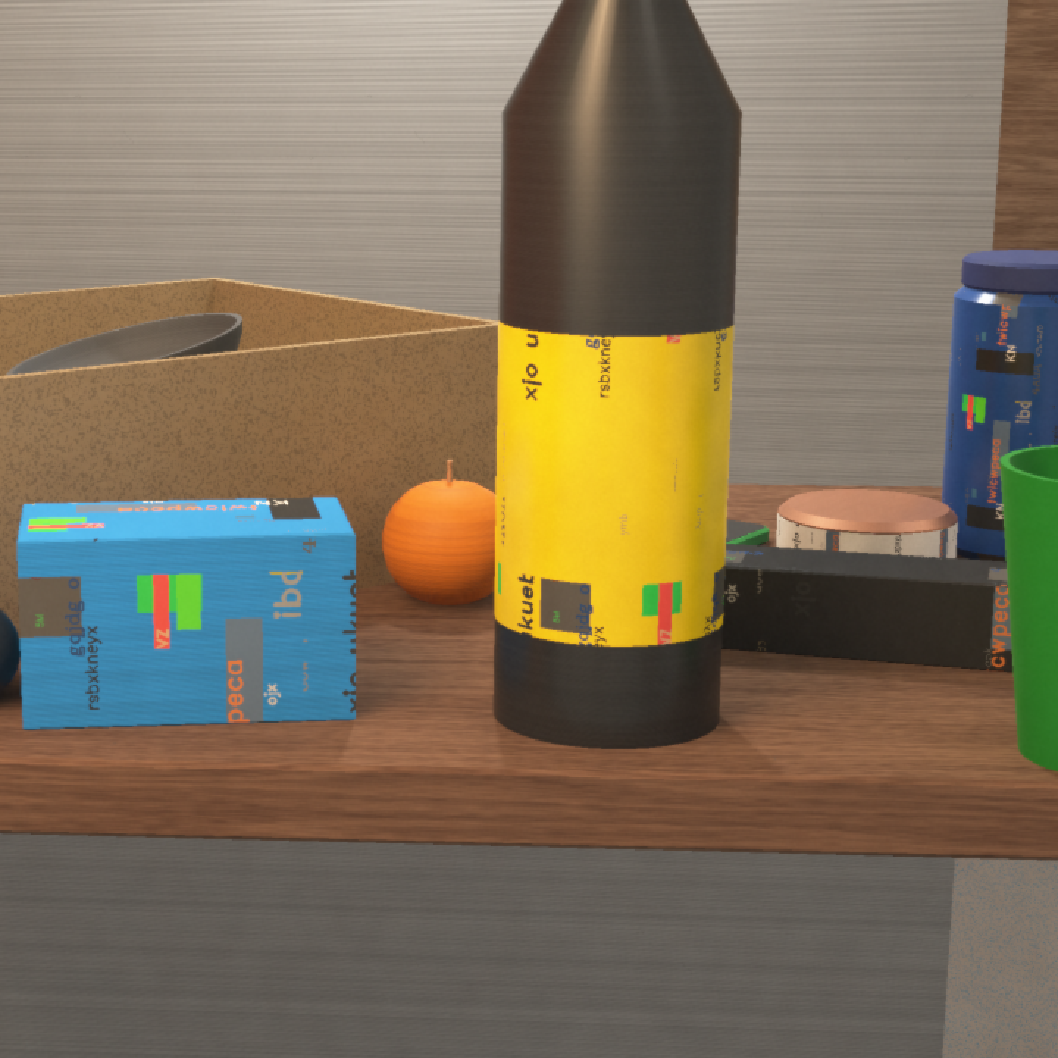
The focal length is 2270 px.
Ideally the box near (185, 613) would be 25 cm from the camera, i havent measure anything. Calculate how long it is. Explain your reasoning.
Distance: about 86.8 cm
Opposite edges: (20, 617), (355, 607)
Size in pixels = sqrt((355 - 20)^2 + (617 - 607)^2) = 335 px
True size = distance * size in pixels / focal length = 86.8 * 335 / 2270 = 12.8 cm
